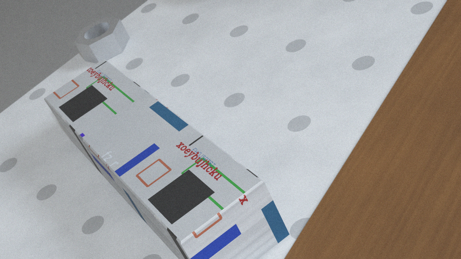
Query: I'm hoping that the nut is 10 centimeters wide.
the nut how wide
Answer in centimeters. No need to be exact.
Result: 4 centimeters.
